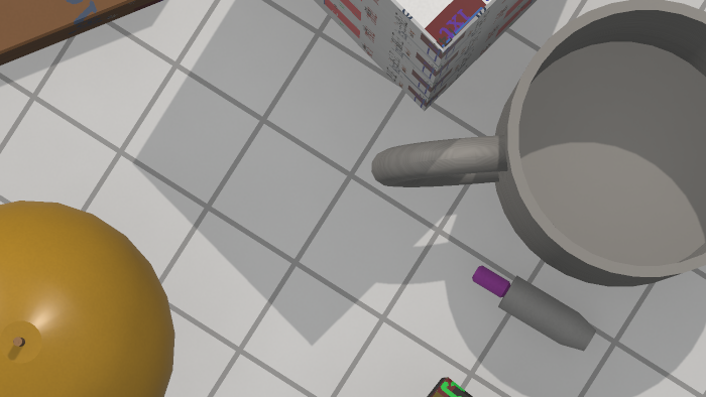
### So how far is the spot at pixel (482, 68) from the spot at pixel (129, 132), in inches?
4.2 inches

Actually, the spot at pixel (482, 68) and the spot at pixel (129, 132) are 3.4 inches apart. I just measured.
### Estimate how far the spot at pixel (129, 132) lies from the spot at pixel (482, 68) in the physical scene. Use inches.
3.4 inches

